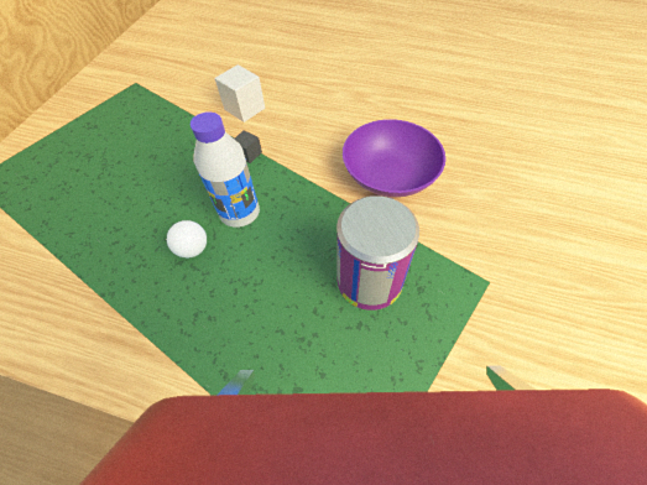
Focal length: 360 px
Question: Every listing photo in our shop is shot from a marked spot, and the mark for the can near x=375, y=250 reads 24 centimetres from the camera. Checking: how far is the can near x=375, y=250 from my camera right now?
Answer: Depth: 24 centimetres.

